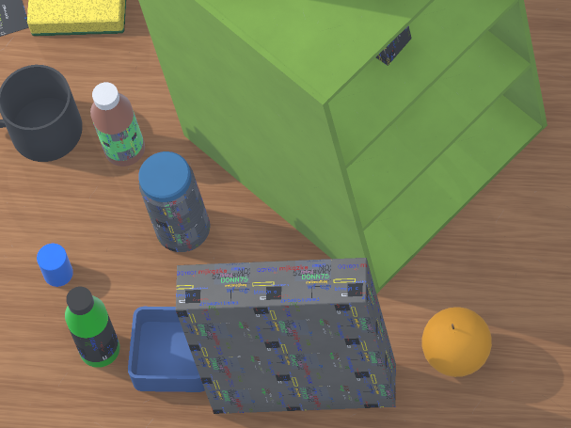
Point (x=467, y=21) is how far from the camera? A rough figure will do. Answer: Approximately 5.3 m.
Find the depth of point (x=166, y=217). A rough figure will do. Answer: Approximately 5.5 m.
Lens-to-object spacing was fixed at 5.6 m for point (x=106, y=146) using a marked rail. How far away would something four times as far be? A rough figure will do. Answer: 22.4 m.
